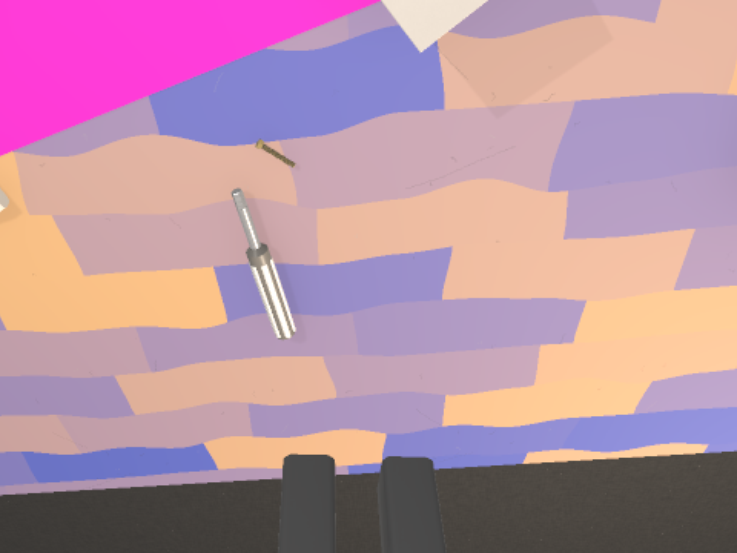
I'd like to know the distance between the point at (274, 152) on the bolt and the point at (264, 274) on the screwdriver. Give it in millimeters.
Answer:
74 mm
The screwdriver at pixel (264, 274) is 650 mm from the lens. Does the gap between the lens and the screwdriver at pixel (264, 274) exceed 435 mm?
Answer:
Yes
